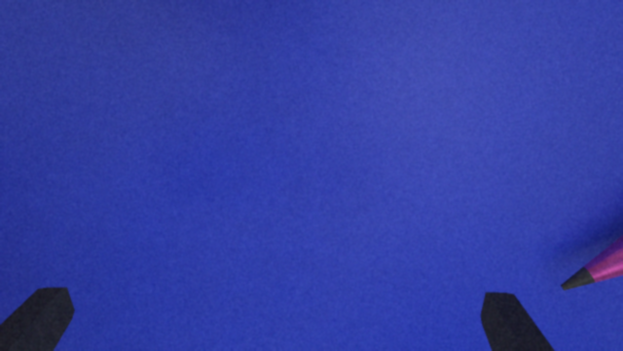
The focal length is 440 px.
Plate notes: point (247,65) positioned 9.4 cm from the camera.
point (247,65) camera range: 9.4 cm
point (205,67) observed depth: 9.4 cm
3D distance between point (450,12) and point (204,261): 8 cm
